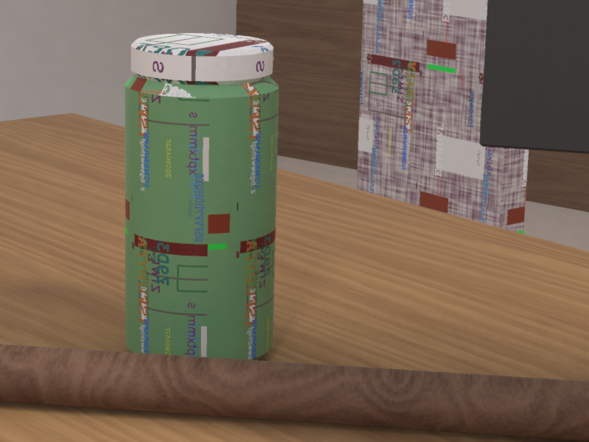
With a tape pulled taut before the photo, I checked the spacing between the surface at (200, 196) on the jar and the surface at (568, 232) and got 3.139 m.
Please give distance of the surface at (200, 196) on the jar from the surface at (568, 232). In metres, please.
3.139 m
